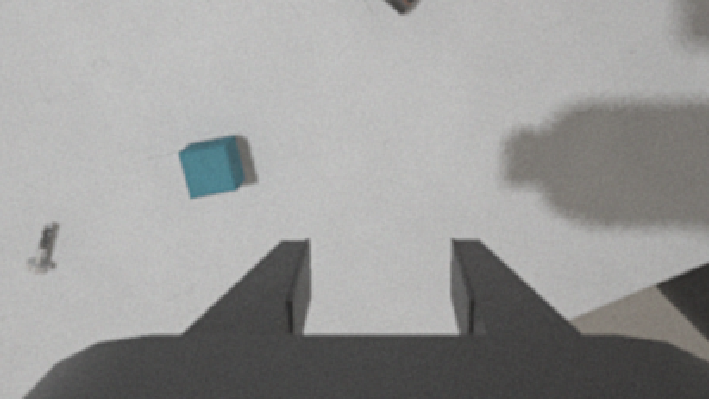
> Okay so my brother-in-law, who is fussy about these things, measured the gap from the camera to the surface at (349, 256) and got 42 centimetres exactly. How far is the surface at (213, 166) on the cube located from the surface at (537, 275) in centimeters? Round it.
It comes to 21 centimetres.
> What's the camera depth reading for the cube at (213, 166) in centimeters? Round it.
The camera is 38 centimetres from the cube at (213, 166).
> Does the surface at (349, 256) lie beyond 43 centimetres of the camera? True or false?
false
